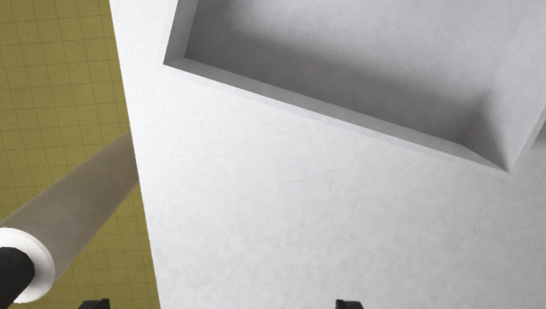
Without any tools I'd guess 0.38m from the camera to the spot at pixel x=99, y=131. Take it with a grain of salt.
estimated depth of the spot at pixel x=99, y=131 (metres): 1.01
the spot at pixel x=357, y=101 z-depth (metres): 0.39
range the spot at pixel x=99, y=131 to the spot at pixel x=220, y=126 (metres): 0.73
